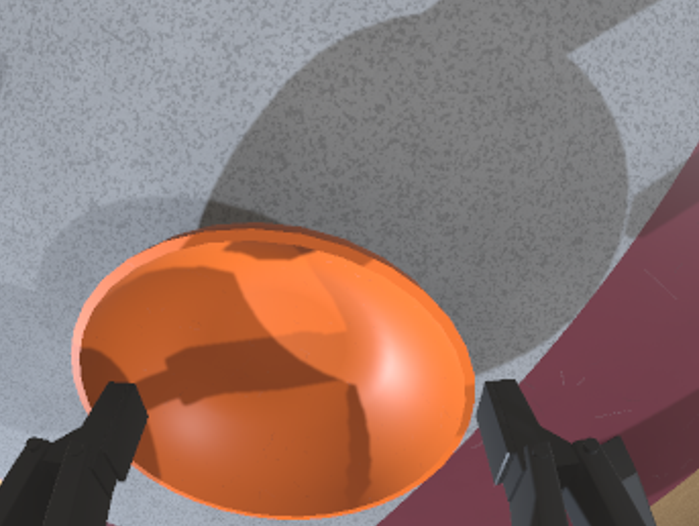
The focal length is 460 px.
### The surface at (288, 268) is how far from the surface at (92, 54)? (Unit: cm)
9.2 cm

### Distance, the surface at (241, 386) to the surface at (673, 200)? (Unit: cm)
18 cm

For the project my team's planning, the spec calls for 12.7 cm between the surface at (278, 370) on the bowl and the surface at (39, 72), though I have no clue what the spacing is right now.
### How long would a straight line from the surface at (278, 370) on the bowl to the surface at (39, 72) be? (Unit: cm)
13.5 cm

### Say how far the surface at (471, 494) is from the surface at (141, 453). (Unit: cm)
17.2 cm

